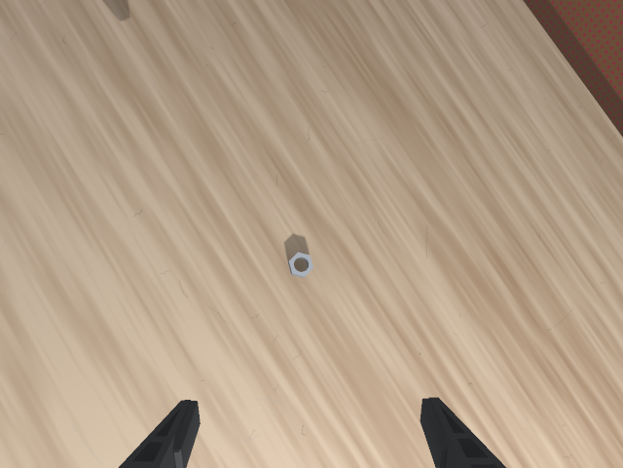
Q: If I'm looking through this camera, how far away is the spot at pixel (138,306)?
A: Maybe 230 mm.
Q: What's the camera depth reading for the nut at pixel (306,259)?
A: The depth is 244 mm.
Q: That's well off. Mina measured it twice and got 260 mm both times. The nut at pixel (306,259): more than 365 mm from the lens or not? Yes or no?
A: no
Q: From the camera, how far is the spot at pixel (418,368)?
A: The camera is 263 mm from the spot at pixel (418,368).
